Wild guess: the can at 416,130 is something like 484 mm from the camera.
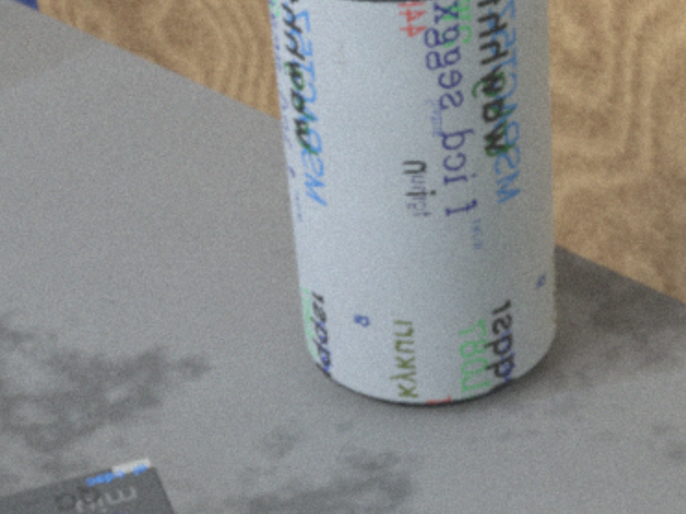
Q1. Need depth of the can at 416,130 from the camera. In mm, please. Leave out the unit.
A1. 490

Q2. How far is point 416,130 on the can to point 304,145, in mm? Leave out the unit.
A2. 32

